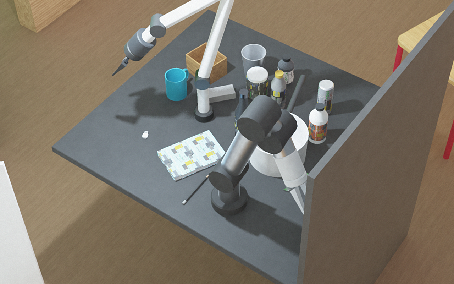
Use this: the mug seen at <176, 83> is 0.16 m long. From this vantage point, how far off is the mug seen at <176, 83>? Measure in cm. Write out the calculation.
True size = 16.0 cm, as given
Edges: (176, 68), (176, 100)
Apparent size = 100 − 68 = 32 px
Focal length ≈ 810 px
Depth = focal length × true size / apparent size = 810 × 16.0 / 32 = 405.0 cm
